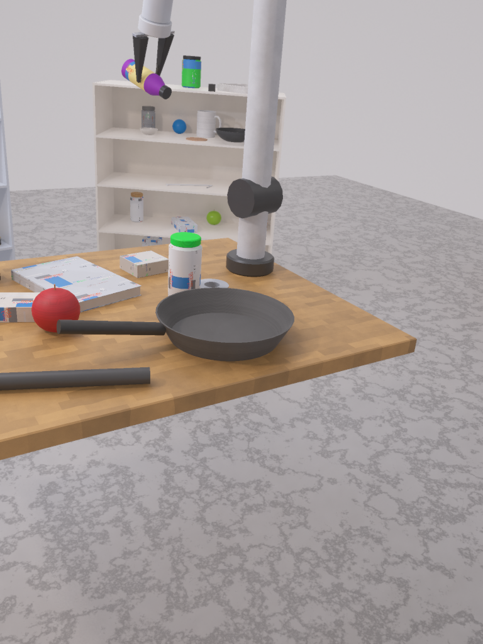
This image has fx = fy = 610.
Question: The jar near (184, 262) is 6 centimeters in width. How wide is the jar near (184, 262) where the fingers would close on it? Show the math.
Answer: Actual size ≈ 6.0 cm (given)
There's nothing to calculate: the width is 6.0 cm.
